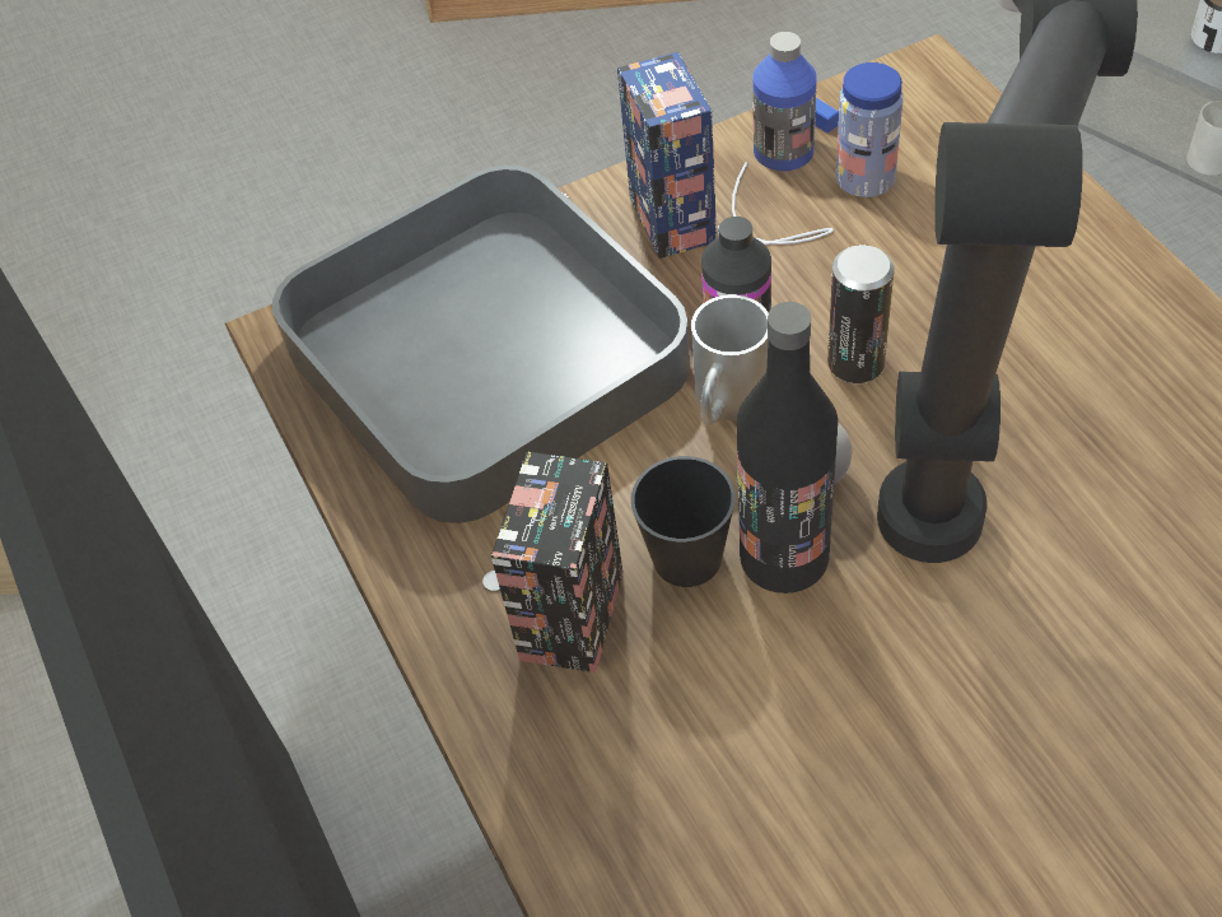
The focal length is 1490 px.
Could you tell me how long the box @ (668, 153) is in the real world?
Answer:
~0.6 ft.
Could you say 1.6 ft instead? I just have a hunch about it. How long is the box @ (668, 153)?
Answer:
~0.6 ft.
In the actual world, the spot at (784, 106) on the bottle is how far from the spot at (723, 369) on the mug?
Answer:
~1.1 ft.
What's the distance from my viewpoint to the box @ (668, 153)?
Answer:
~4.5 ft.
